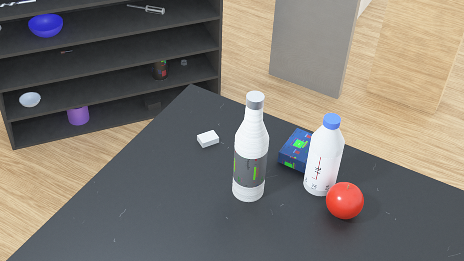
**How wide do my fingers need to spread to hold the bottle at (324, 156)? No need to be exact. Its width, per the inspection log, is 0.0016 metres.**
That 0.0016 metres doesn't fit this picture. I'd estimate 0.06 metres.

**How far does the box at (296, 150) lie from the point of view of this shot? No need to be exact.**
Looks like 1.14 metres.

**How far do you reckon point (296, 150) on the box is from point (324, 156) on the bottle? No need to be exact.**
approx 0.12 metres

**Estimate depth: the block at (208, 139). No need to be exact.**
The camera is 1.18 metres from the block at (208, 139).

